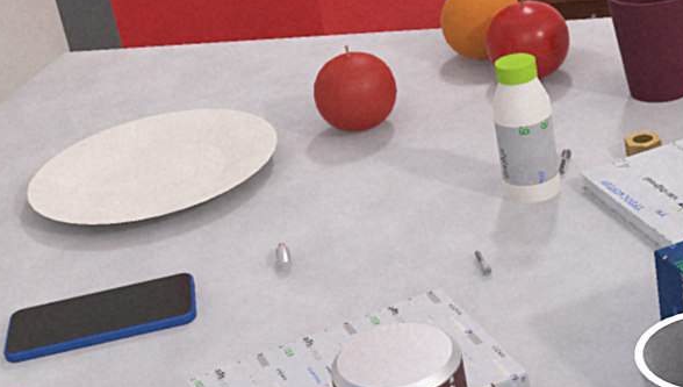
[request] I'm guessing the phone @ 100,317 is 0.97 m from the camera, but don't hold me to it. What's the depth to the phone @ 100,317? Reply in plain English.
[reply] About 1.018 m.
